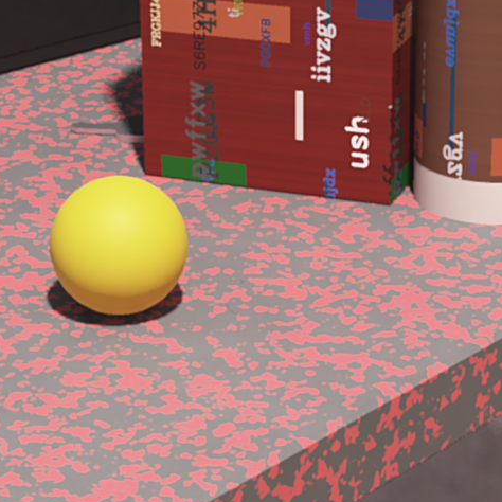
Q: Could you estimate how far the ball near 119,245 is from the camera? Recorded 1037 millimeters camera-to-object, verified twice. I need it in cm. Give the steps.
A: Depth = 103.7 cm (from the question)
No estimate is needed, so the answer is 103.7 cm.
